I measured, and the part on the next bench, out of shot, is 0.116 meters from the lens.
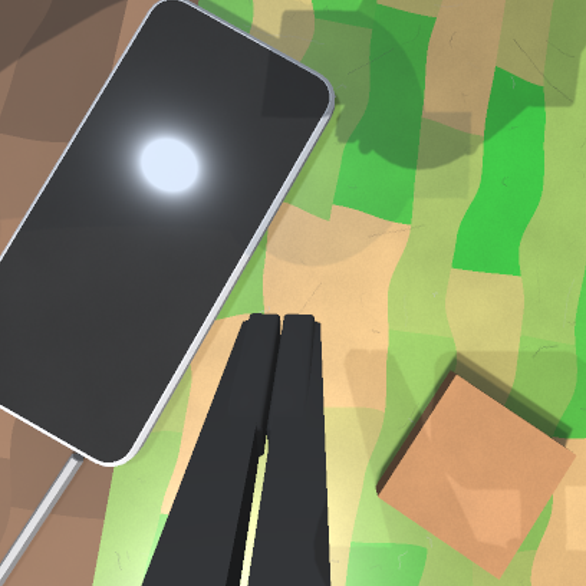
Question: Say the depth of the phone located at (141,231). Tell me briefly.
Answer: Estimated at 0.168 meters.

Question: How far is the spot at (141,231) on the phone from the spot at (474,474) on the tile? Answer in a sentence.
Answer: They're about 0.142 meters apart.

